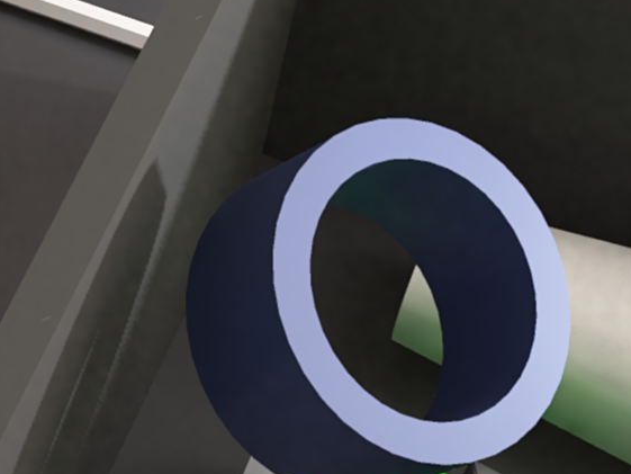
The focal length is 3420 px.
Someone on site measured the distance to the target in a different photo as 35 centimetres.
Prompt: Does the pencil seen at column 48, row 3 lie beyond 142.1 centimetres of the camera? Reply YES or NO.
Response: NO.

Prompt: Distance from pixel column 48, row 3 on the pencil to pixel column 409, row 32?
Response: It comes to 15.9 centimetres.

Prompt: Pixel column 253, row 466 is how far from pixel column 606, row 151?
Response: Just about 17.1 centimetres.

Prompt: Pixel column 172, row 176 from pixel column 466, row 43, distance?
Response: Close to 15.7 centimetres.

